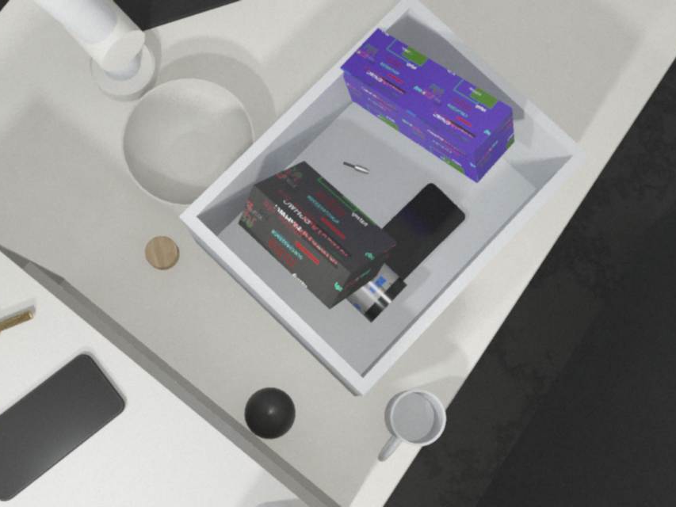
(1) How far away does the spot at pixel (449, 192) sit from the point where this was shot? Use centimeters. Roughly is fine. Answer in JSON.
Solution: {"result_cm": 119}
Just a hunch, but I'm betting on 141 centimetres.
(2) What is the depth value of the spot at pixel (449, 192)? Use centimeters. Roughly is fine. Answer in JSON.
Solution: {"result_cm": 119}
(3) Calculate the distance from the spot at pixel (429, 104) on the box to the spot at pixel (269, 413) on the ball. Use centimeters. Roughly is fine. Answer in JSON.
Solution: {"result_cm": 43}
